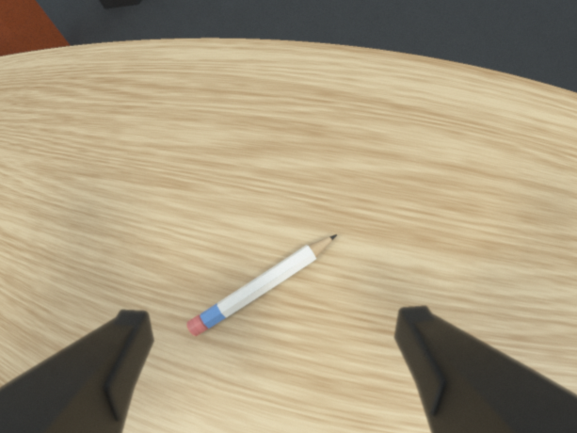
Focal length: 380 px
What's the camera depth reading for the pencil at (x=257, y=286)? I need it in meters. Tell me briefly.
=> Seen from the camera, the pencil at (x=257, y=286) lies at a depth of 0.19 metres.
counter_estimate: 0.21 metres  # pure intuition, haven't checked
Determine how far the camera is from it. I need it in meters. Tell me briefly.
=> Measured from the camera, the pencil at (x=257, y=286) is 0.19 metres away.
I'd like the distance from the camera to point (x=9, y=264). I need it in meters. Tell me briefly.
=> Along the camera's viewing axis, point (x=9, y=264) is 0.24 metres out.
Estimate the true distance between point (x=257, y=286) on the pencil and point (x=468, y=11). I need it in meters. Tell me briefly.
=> A string stretched from point (x=257, y=286) on the pencil to point (x=468, y=11) would measure 1.76 metres.
